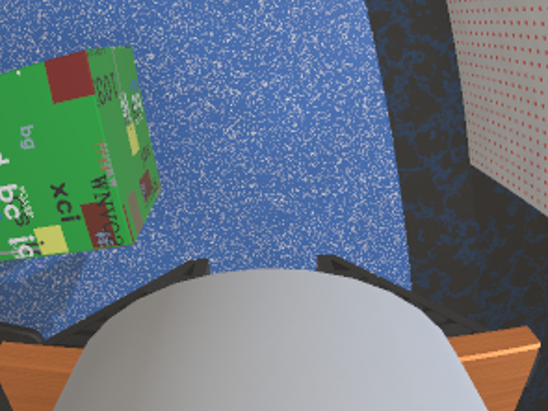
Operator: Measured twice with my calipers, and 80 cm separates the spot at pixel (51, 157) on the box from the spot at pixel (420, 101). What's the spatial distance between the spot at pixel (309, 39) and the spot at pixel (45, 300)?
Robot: 23.5 cm
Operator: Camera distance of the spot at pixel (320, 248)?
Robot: 26.3 cm
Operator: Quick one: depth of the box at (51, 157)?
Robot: 16 cm
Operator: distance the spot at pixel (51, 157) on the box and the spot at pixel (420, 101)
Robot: 80 cm
